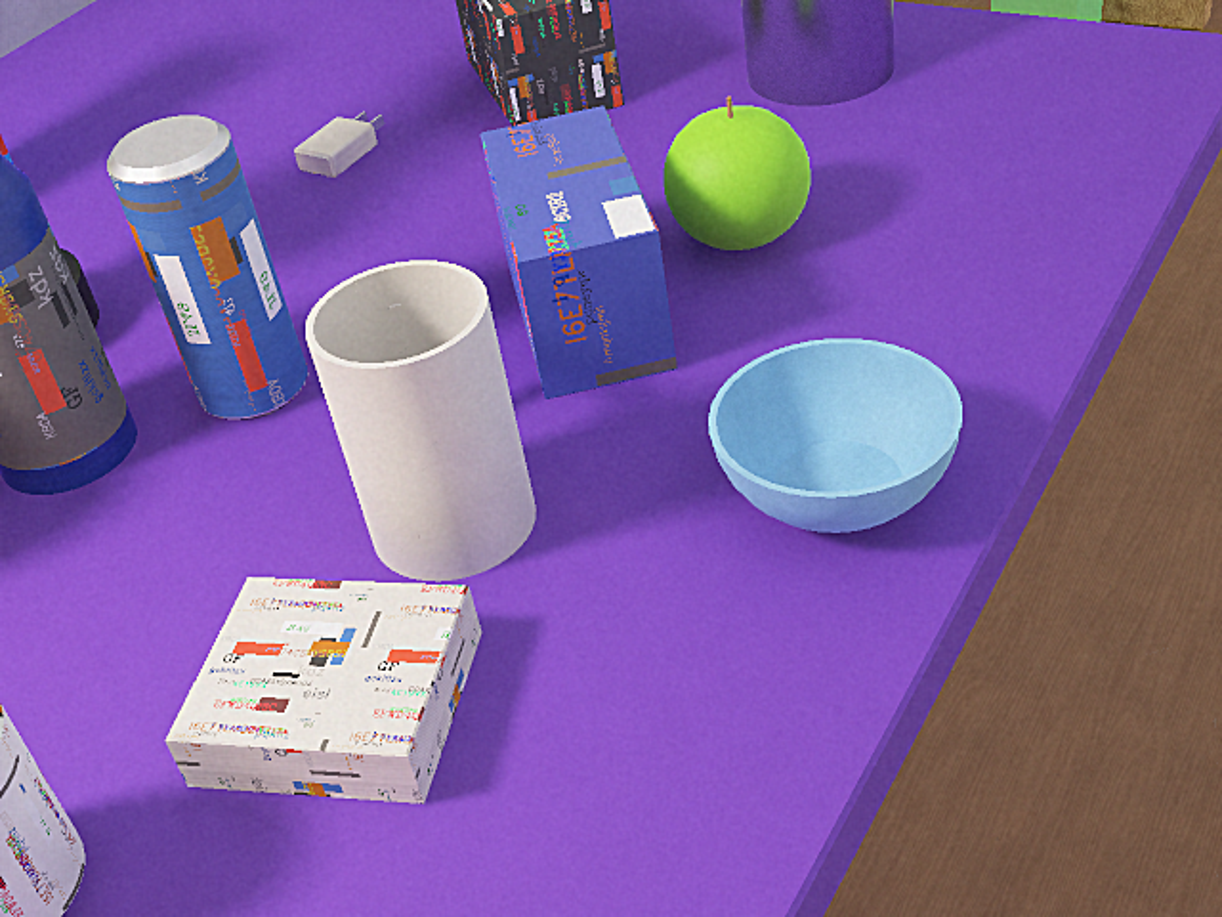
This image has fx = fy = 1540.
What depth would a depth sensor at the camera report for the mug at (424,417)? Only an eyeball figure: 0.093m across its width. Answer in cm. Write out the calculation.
Real size ≈ 6.7 cm
Opposite edges: (342, 448), (509, 394)
Size in the image = √((509 − 342)² + (448 − 394)²) = 176 px
Distance from the camera = focal length × real size ÷ size in the image = 1540 × 6.7 ÷ 176 = 58.6 cm
